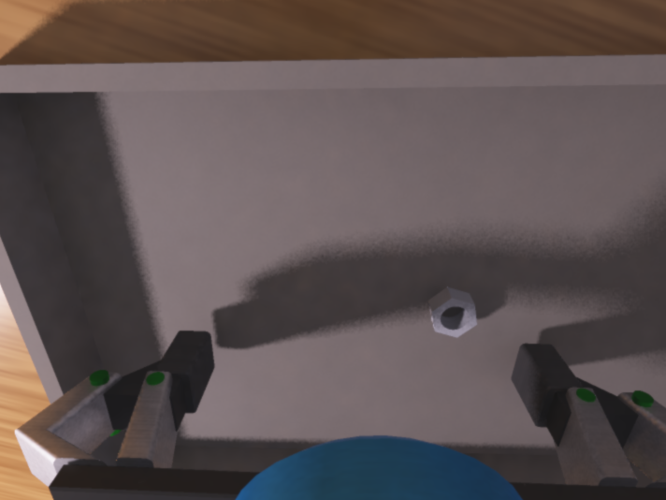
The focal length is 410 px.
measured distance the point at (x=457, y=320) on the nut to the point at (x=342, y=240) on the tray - 45 mm
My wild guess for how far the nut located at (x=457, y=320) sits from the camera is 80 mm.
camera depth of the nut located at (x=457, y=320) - 129 mm
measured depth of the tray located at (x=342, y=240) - 122 mm
